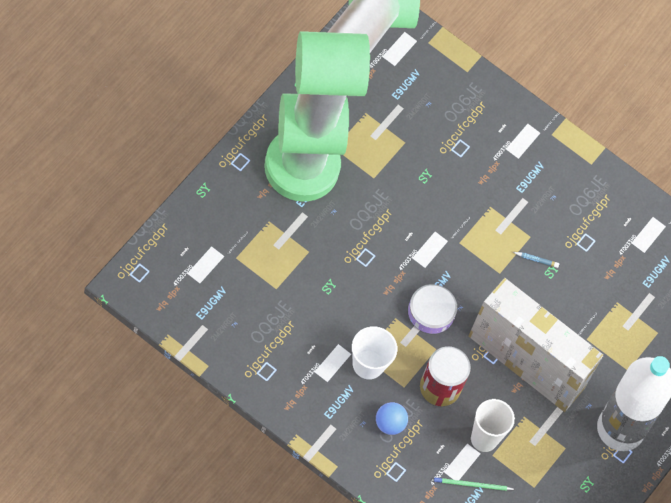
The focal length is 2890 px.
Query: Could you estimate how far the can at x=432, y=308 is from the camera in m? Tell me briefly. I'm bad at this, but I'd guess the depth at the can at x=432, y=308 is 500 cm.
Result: The can at x=432, y=308 sits about 5.15 m away.
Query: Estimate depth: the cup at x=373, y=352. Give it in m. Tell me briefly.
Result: Maybe 5.14 m.
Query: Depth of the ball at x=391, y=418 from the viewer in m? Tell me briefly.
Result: Around 5.04 m.
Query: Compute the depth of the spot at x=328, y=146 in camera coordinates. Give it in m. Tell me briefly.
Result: It's about 5.08 m away.
